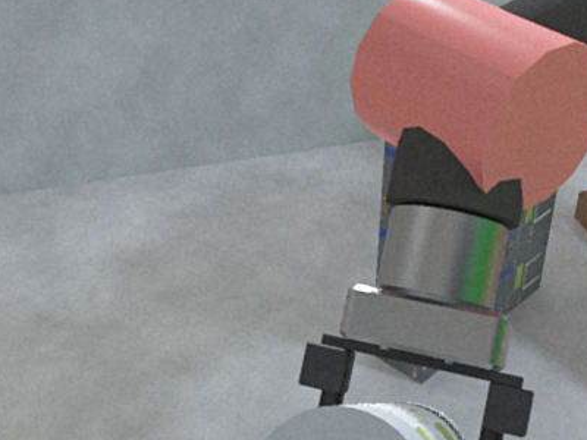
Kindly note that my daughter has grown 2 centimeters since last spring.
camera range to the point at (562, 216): 104 centimeters
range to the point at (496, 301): 88 centimeters
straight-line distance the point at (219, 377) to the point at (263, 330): 7 centimeters
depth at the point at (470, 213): 52 centimeters
